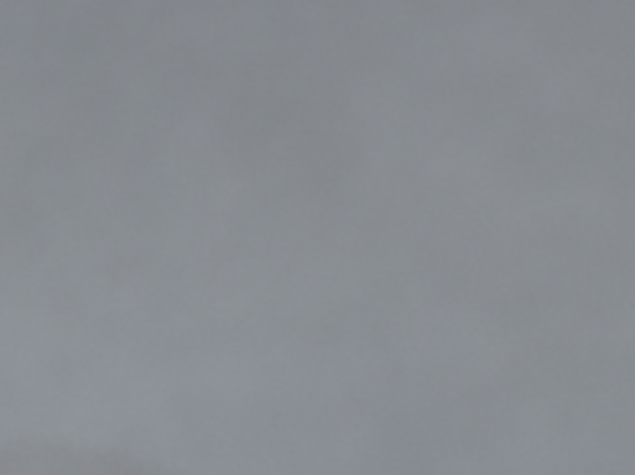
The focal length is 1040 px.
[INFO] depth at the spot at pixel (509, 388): 0.213 m.
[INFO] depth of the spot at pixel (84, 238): 0.257 m.
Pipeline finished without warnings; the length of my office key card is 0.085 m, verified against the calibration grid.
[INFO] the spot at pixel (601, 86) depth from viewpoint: 0.237 m.
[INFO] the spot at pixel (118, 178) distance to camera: 0.261 m.
